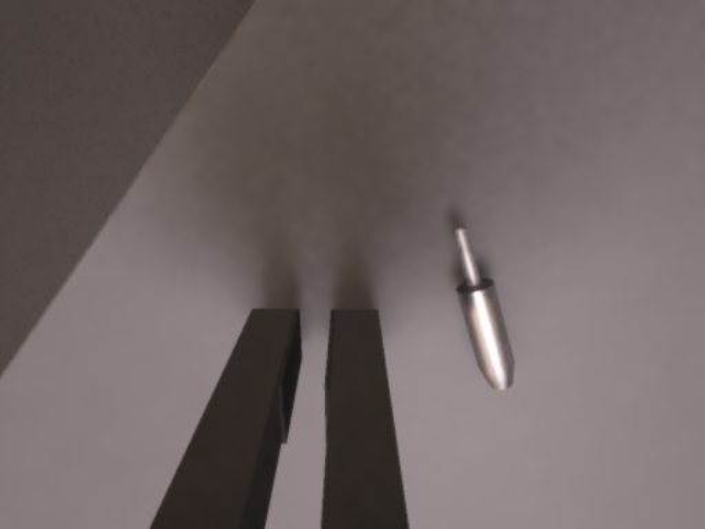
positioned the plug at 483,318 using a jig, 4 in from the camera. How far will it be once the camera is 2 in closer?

2 in

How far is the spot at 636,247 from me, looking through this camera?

4 in

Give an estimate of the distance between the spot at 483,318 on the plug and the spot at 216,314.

3 in

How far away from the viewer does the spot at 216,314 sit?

5 in

